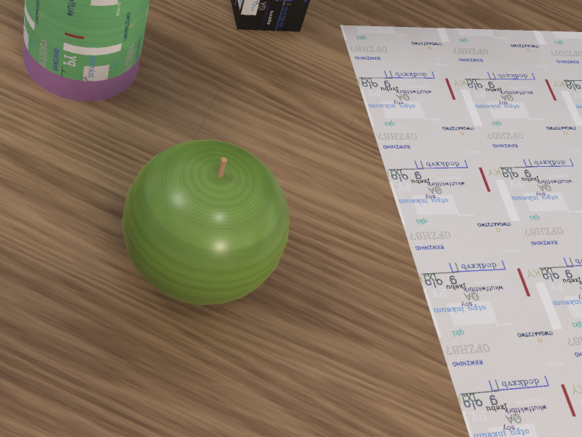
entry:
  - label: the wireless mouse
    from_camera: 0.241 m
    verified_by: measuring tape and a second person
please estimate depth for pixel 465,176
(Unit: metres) 0.564
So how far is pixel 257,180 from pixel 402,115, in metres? 0.161
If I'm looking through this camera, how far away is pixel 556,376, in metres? 0.5
